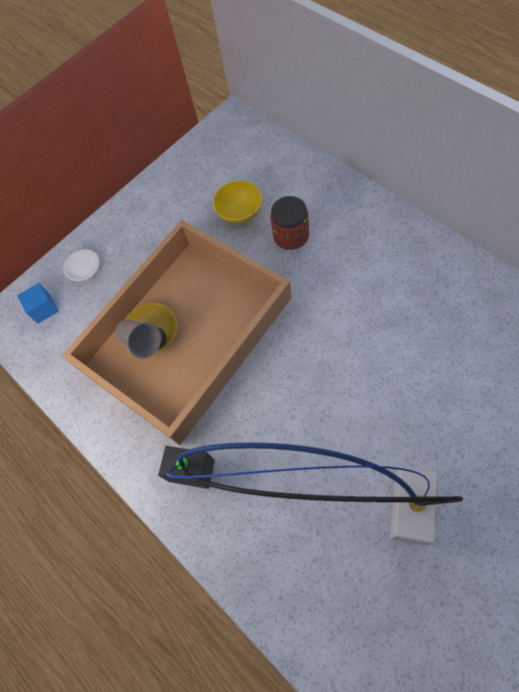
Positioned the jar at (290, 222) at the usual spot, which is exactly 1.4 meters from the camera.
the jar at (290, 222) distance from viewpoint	1.4 meters
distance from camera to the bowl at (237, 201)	1.591 meters
